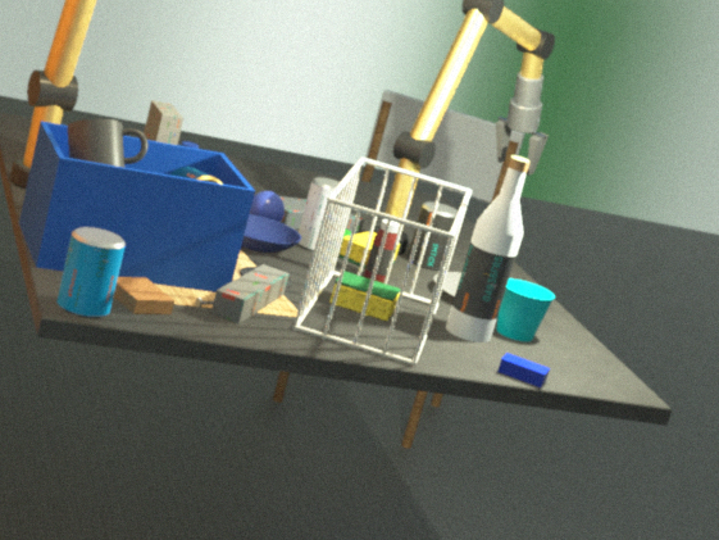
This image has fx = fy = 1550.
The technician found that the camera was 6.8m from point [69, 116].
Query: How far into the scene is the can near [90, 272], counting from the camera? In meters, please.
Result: 2.13
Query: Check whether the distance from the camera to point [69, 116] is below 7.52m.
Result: Yes.
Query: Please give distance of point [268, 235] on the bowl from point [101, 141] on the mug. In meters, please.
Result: 0.5
